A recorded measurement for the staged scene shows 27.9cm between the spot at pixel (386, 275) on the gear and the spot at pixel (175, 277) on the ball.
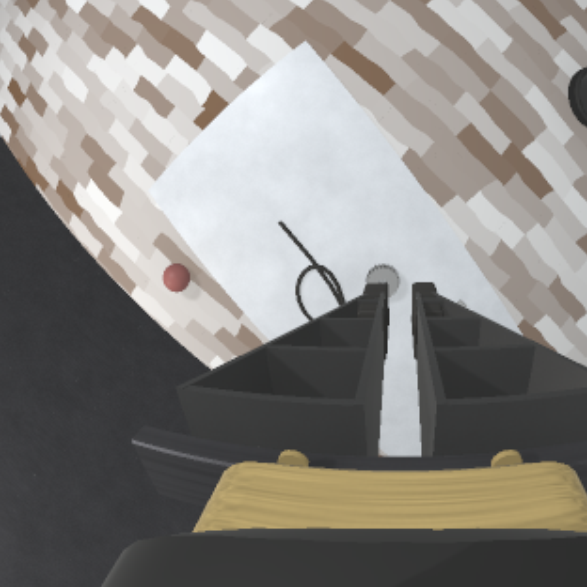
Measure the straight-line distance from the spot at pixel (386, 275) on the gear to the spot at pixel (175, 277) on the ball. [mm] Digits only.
279
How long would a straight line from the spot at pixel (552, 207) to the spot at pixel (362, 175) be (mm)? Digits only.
252
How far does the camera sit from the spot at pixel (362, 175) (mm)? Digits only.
410
